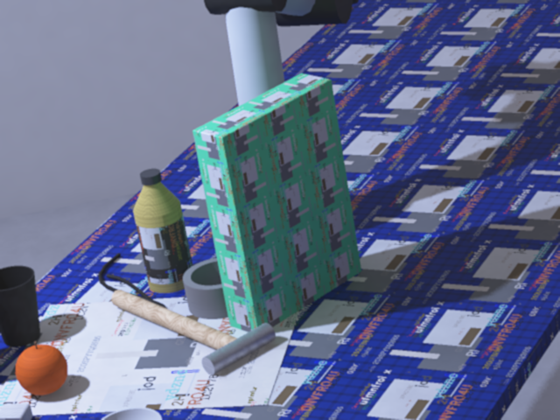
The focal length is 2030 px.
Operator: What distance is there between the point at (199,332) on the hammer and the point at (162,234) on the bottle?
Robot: Around 0.2 m.
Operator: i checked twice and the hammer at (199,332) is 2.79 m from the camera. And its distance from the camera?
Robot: 2.79 m.
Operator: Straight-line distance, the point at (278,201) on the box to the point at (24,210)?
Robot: 2.9 m
